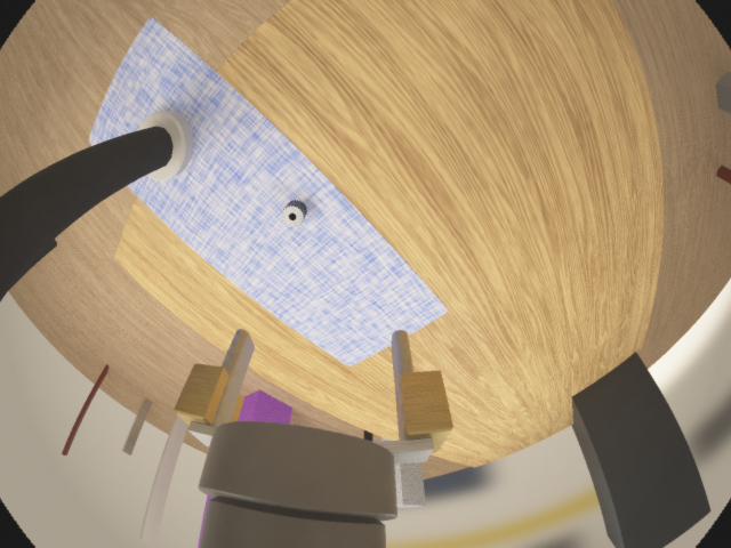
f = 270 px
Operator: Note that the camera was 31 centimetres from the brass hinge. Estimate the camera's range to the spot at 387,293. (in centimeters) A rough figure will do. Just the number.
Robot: 38
